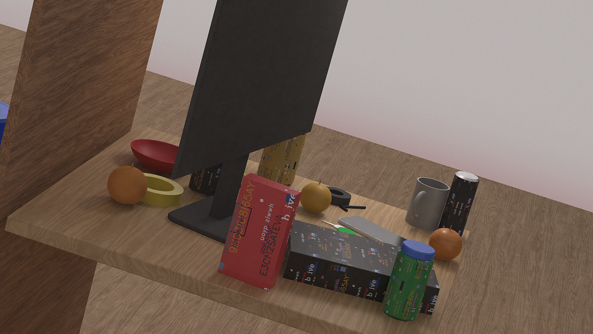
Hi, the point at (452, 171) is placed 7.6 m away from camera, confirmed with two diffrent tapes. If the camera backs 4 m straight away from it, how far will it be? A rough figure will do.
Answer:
11.6 m
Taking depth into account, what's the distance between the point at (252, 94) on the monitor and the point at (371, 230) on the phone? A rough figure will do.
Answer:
0.5 m
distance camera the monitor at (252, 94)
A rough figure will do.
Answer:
2.9 m
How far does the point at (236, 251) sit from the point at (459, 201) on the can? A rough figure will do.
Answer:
0.7 m
